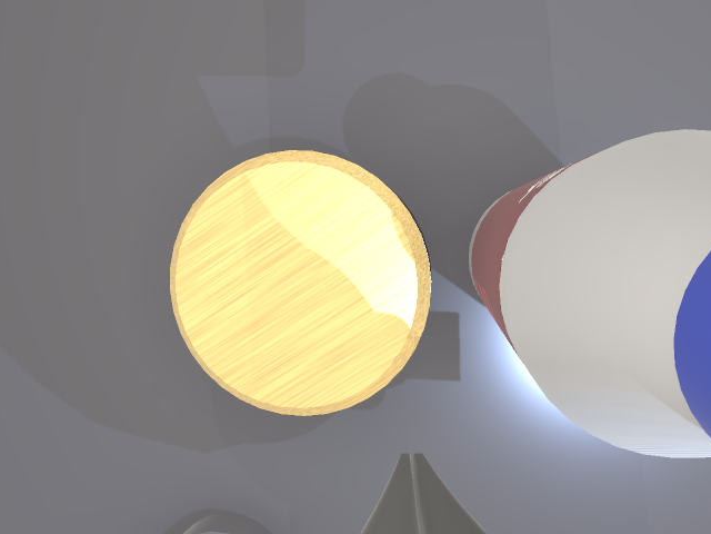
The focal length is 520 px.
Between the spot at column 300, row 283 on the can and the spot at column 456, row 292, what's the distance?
About 6.1 centimetres.

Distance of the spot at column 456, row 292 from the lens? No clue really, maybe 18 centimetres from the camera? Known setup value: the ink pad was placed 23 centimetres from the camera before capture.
About 19 centimetres.

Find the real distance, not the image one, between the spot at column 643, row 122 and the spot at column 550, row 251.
About 13 centimetres.

